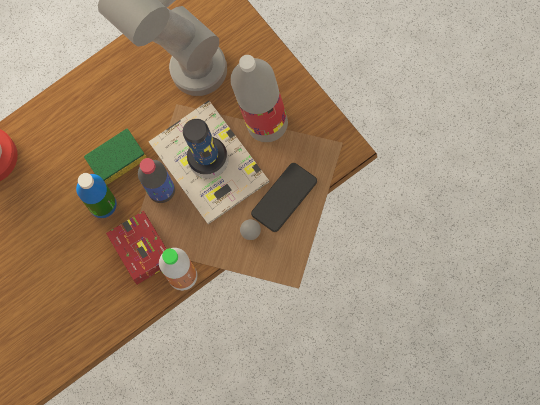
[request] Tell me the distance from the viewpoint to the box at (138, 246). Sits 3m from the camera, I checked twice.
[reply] 3m.
